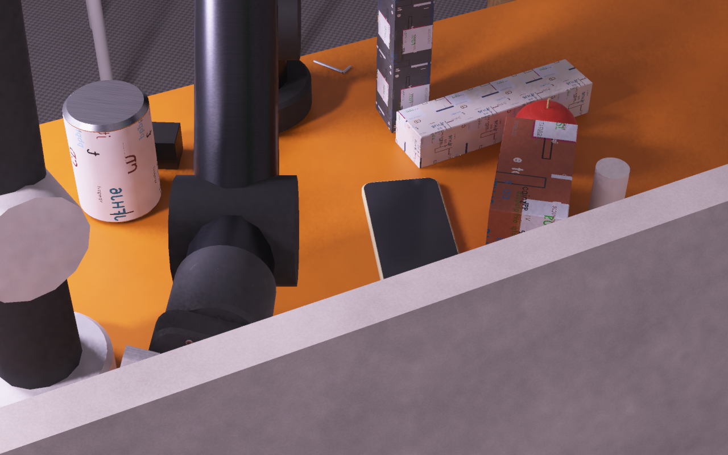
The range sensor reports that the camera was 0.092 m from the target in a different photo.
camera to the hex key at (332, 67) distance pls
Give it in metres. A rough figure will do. 1.28
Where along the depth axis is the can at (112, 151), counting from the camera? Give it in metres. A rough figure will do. 1.04
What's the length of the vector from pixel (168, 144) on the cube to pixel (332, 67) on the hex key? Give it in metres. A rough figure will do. 0.23
